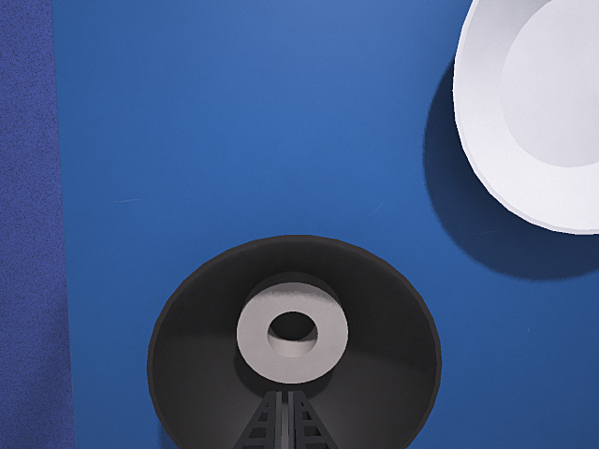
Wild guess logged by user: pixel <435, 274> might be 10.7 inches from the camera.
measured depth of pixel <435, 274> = 8.8 inches
